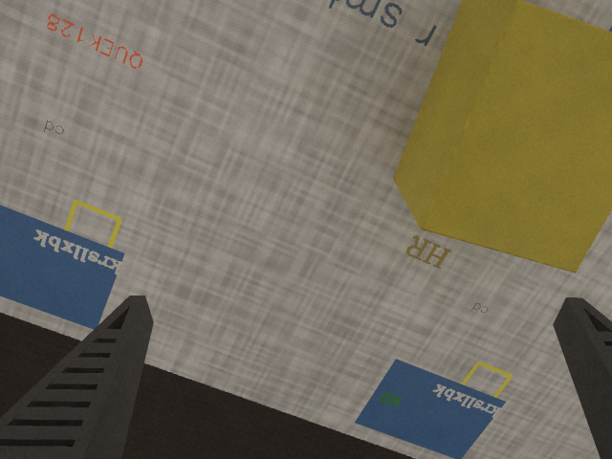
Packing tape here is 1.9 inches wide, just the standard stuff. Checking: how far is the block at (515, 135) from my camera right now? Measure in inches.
6.5

